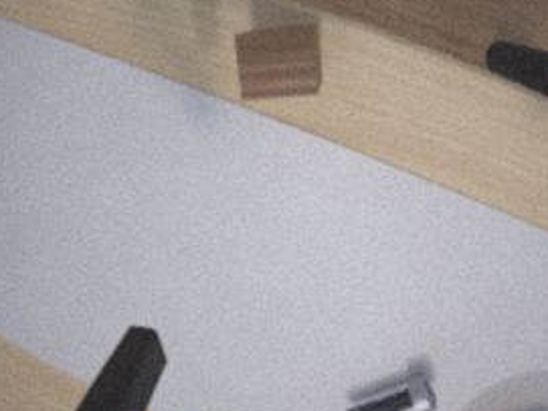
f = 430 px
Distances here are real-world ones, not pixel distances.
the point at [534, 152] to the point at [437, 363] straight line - 4.8 in
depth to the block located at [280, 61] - 5.1 in
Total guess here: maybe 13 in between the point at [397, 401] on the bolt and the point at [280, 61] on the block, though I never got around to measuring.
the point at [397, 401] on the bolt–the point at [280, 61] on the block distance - 7 in
